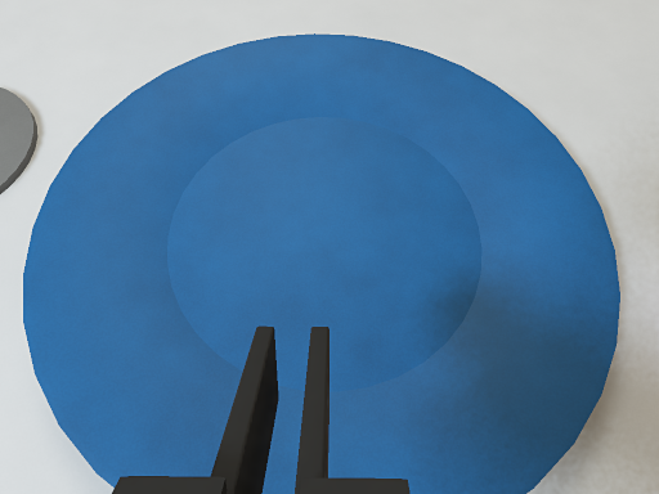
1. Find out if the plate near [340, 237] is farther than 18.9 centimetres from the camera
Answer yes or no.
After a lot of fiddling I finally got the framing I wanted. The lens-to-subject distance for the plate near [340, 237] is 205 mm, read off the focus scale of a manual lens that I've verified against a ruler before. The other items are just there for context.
Yes.
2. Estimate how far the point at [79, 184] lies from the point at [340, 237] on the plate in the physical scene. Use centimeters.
Straight line: 12.3 centimetres.
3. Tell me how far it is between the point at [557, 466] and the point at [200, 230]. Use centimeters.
I get 17.6 centimetres.
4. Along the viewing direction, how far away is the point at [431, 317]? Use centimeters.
18.7 centimetres from the camera.
